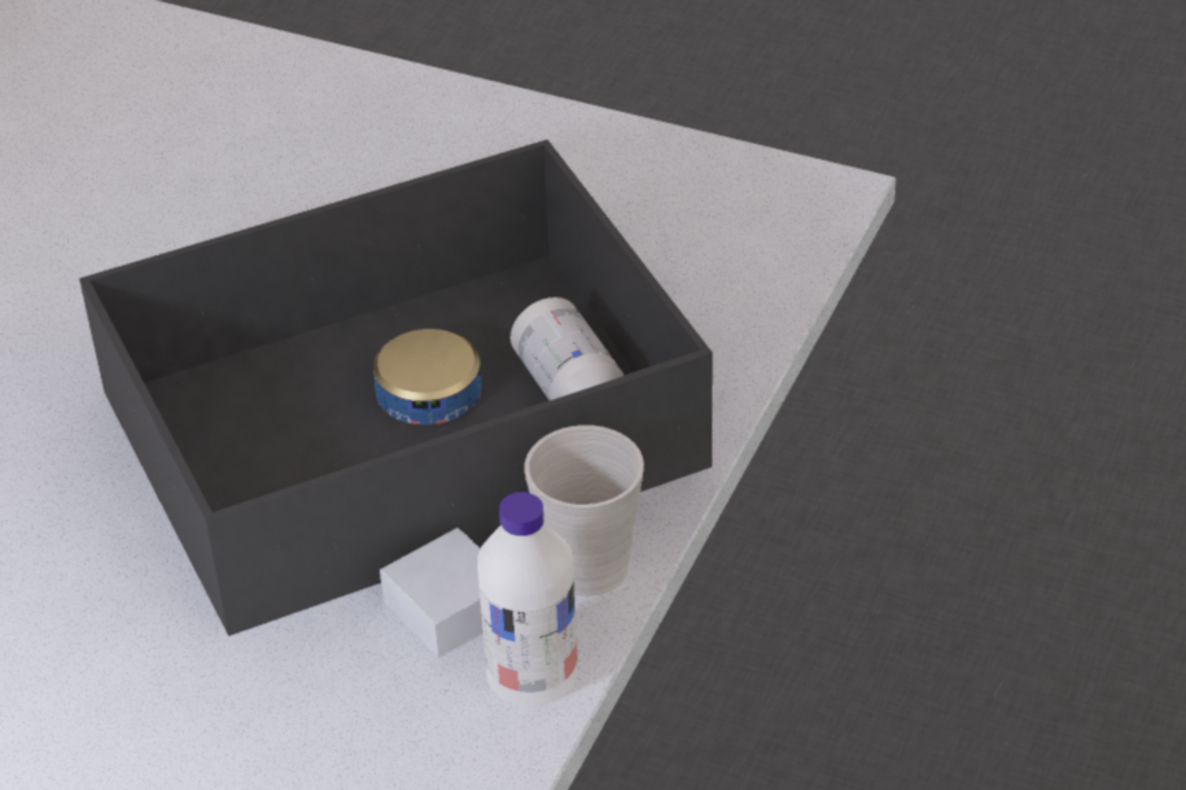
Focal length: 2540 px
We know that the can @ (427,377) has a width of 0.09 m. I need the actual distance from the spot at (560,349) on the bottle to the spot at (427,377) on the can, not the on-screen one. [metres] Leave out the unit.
0.12
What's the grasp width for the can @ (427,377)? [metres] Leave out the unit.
0.09
